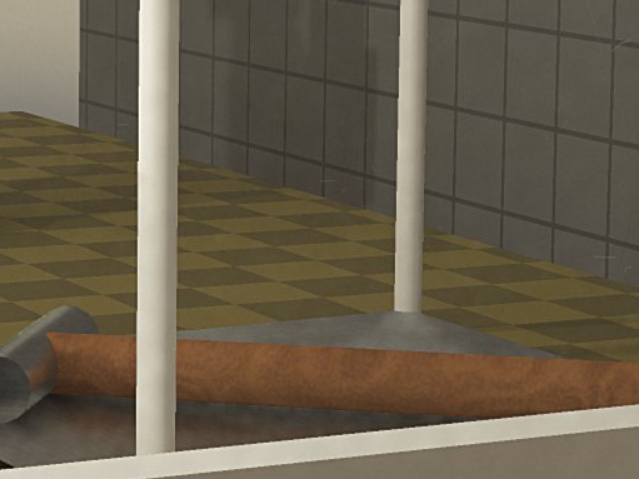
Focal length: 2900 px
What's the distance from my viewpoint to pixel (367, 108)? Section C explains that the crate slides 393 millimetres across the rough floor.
The camera is 1875 millimetres from pixel (367, 108).
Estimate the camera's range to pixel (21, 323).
Roughly 1395 millimetres from the viewpoint.
